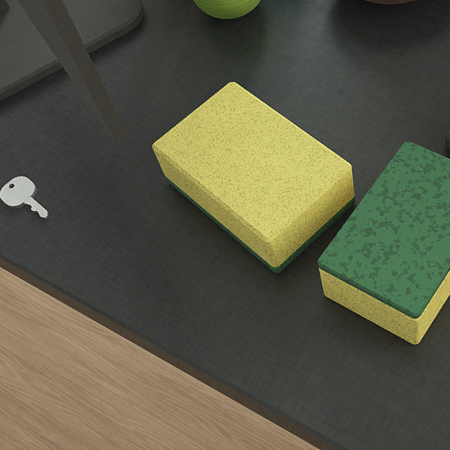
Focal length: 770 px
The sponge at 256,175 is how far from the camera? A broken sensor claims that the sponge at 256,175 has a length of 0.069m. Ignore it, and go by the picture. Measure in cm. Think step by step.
Real span ≈ 11.6 cm
Edge pixels: (190, 114), (325, 229)
Span in the image = √((325 - 190)² + (229 - 114)²) = 177 px
Depth = focal length · real span / span in the image = 770 · 11.6 / 177 = 50.5 cm
